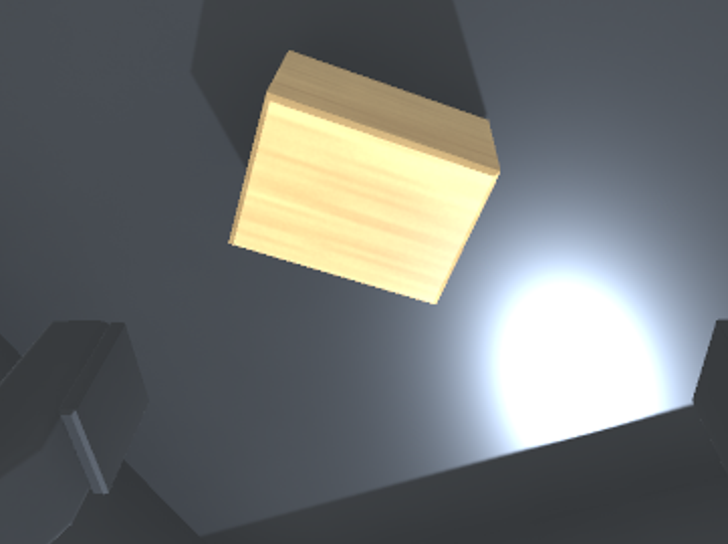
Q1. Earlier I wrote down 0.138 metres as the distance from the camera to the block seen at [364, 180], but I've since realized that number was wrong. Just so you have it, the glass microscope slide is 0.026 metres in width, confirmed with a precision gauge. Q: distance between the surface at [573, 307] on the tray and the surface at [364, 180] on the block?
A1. 0.075 metres

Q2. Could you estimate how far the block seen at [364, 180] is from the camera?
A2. 0.123 metres

